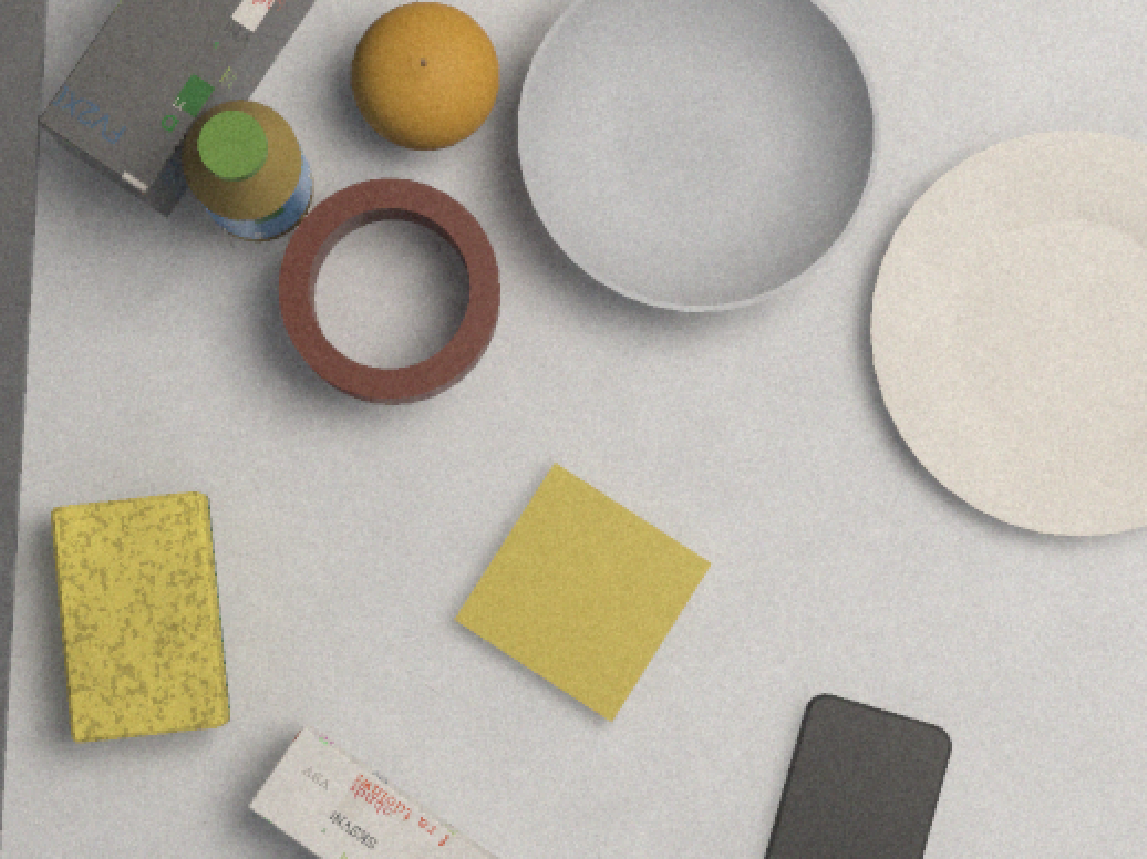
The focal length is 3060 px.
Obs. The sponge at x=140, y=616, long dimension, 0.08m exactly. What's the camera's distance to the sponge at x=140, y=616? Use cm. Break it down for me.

Physical size ≈ 8.0 cm (as stated)
Edge pixels: (128, 500), (151, 733)
Apparent size = √((151 - 128)² + (733 - 500)²) = 234 px
Distance = focal length × physical size / apparent size = 3060 × 8.0 / 234 = 104.6 cm
